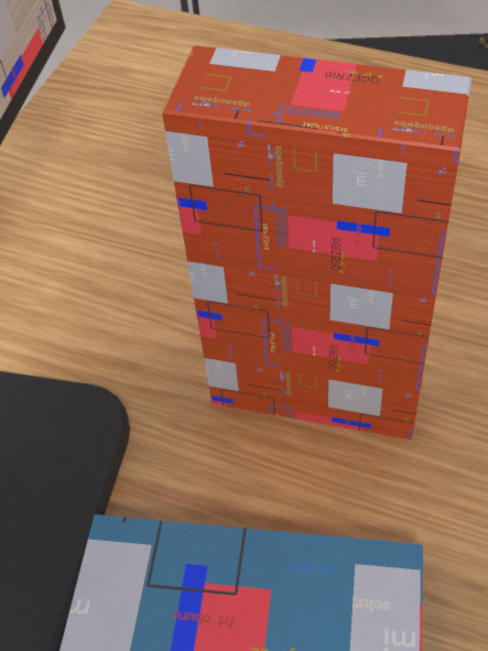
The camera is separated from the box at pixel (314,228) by 323 millimetres.
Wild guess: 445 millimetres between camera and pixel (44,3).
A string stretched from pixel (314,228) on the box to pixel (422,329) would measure 66 millimetres.
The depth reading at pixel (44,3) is 462 millimetres.
